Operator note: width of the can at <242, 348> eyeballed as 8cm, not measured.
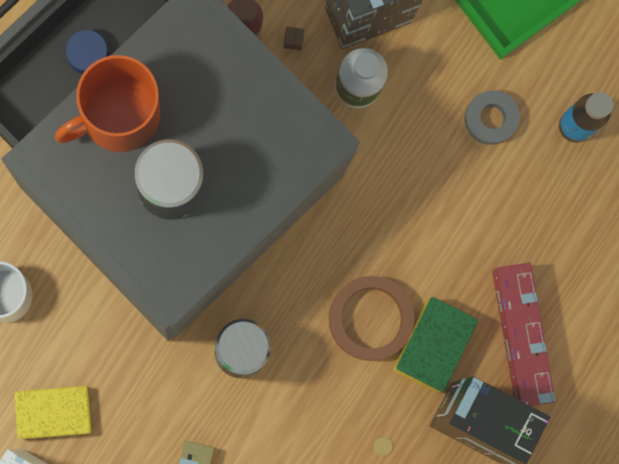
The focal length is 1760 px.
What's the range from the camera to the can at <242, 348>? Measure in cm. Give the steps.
True size ≈ 6.5 cm
Edge pixels: (217, 336), (267, 360)
Apparent size = √((267 − 217)² + (360 − 336)²) = 55 px
Depth = focal length × true size / apparent size = 1760 × 6.5 / 55 = 208.0 cm
